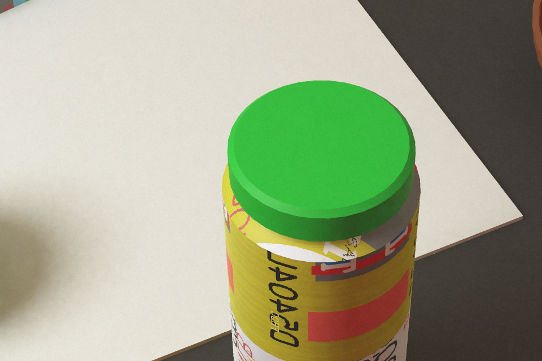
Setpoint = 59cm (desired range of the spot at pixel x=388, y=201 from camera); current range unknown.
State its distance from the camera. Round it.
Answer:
around 43cm
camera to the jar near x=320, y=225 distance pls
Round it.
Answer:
around 43cm
